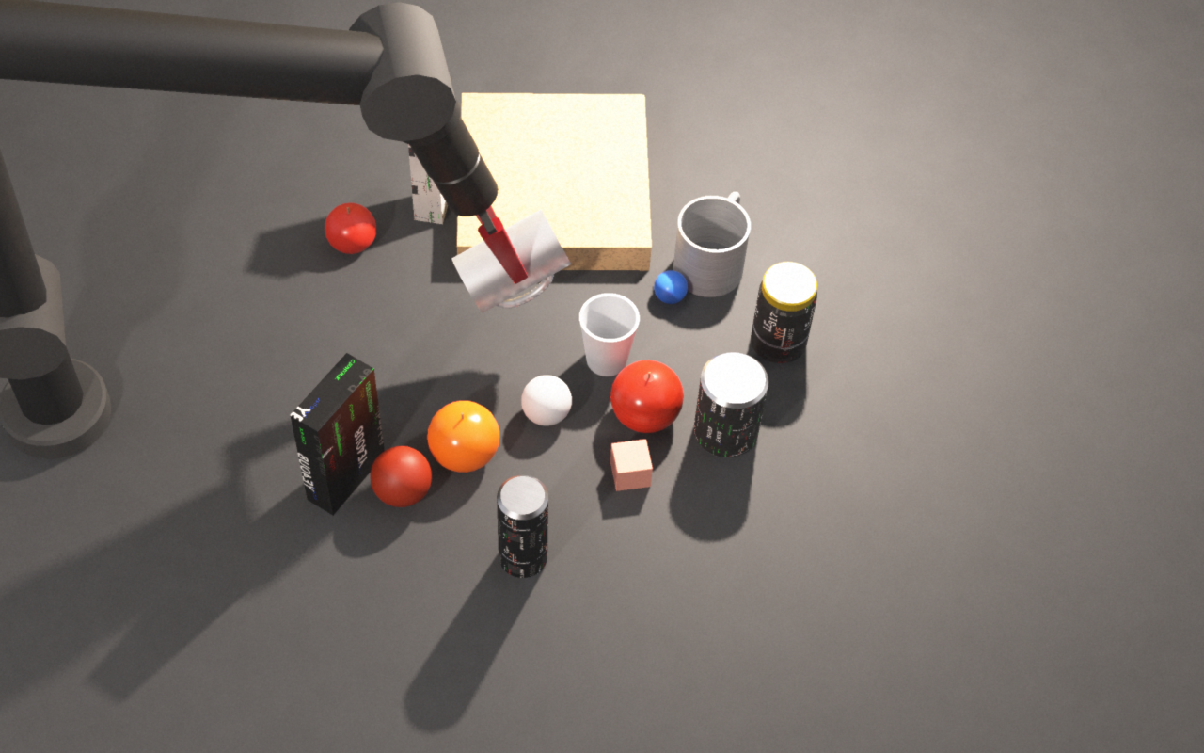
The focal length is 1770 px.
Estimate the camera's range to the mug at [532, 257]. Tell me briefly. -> Estimated at 193 cm.
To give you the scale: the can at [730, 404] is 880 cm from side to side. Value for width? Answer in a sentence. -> I think there's been a mix-up: it looks like 7 cm, not 880 cm.
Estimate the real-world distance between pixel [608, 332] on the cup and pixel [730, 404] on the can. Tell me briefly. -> roughly 22 cm
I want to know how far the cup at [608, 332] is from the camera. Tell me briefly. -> 207 cm, roughly.
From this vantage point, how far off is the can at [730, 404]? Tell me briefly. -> Approximately 191 cm.
